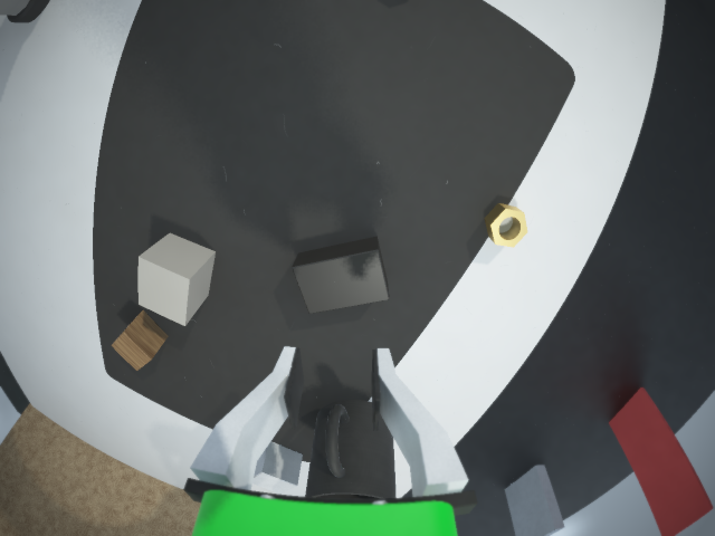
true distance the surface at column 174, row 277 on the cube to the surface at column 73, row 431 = 70.8 cm
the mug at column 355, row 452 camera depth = 23.7 cm
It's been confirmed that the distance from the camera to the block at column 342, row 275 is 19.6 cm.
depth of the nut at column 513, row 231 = 19.5 cm
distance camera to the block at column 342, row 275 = 19.6 cm
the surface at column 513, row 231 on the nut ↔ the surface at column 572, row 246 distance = 6.2 cm
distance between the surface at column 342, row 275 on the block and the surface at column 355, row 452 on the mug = 15.4 cm
